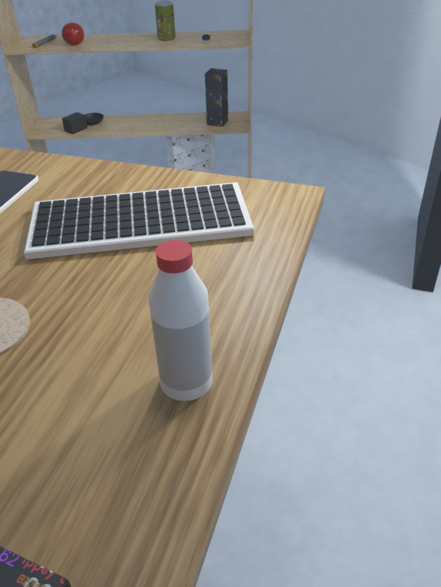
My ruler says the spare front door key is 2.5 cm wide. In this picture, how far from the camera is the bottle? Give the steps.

True size ≈ 5.1 cm
Edge pixels: (151, 321), (209, 318)
Size in pixels = sqrt((209 - 151)^2 + (321 - 318)^2) = 58 px
Focal length ≈ 570 px
Distance = focal length * true size / size in pixels = 570 * 5.1 / 58 = 50.1 cm
